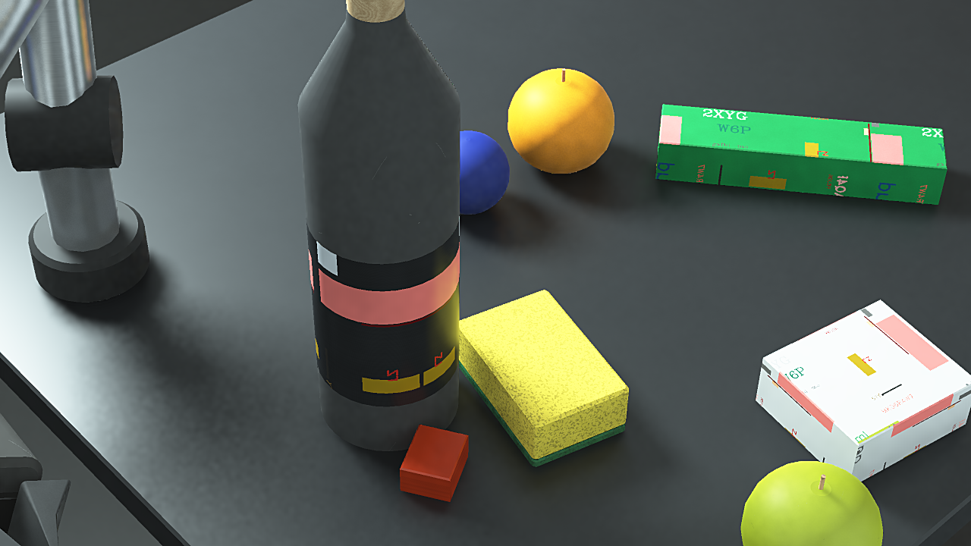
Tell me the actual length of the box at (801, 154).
20.5 centimetres
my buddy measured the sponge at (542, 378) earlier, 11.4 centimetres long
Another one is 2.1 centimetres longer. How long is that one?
13.5 centimetres
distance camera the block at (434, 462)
105.7 centimetres
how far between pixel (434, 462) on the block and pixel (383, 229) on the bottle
17.2 centimetres
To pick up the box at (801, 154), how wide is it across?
5.9 centimetres
